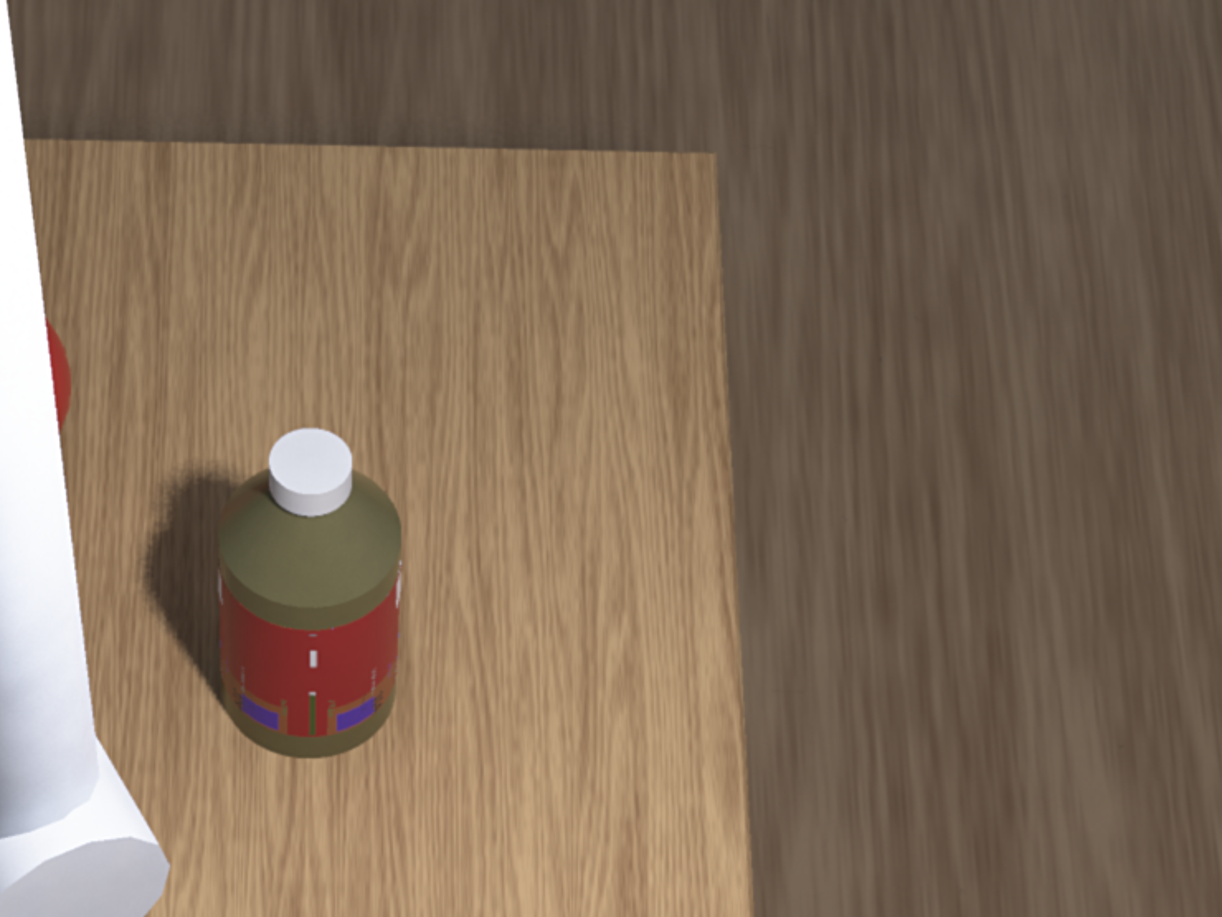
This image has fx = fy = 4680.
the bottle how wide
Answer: 0.07 m
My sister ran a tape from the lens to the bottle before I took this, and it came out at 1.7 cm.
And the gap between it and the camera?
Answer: I think there's been a mix-up: it looks like 1.71 m, not 1.7 cm.
